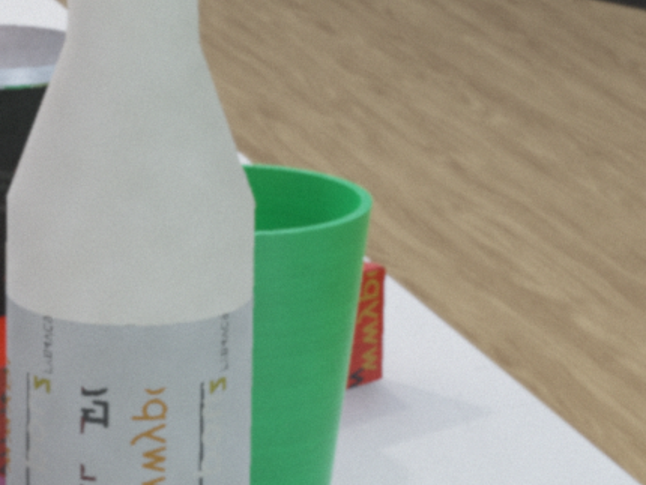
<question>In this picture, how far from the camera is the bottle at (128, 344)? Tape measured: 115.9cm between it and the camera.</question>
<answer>115.9cm</answer>
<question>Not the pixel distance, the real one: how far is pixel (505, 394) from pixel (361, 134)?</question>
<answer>405.4cm</answer>
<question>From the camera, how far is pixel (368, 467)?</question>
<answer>147.9cm</answer>
